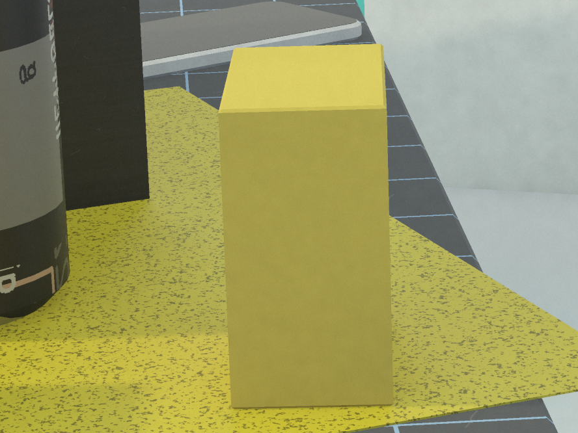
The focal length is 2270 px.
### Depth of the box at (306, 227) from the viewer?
24 in

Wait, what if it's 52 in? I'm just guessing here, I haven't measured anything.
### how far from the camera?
24 in

